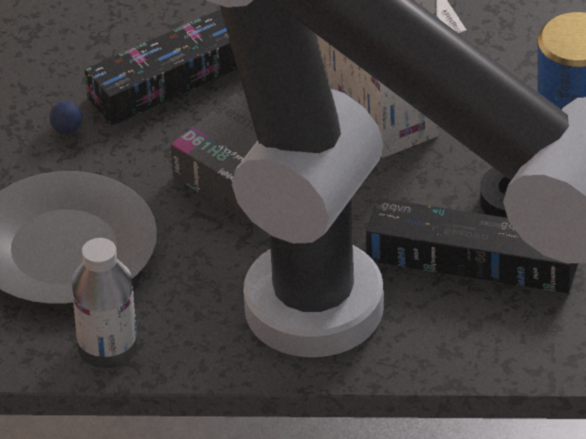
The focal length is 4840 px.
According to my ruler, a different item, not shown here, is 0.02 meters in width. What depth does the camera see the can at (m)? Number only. 4.48
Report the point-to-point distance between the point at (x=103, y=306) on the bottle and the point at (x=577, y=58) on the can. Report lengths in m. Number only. 0.51
